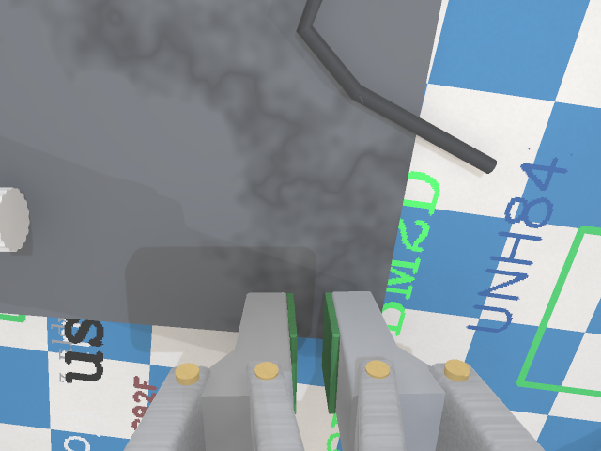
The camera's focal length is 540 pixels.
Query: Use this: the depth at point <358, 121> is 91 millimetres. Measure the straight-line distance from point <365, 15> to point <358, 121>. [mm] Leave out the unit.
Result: 17
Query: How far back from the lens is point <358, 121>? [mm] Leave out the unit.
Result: 91
